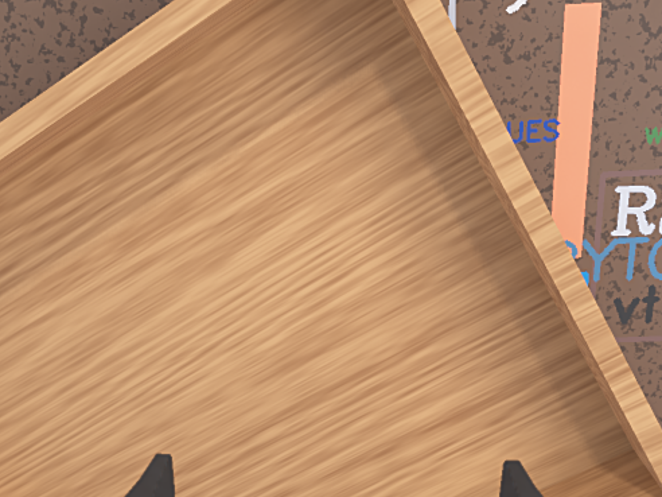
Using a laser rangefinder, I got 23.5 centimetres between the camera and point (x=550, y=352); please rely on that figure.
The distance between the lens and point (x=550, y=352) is 23.5 centimetres.
